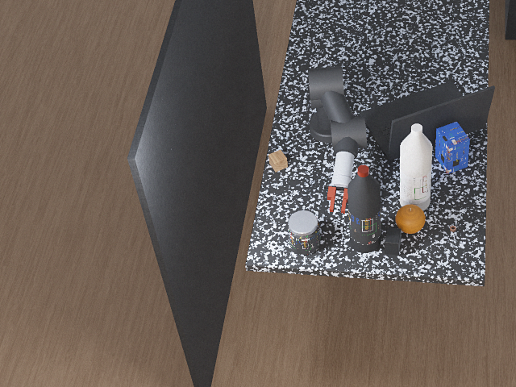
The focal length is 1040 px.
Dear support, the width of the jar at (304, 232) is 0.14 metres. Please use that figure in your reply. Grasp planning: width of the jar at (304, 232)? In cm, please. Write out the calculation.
True size ~ 14.0 cm (from the question)
Answer: 14.0 cm
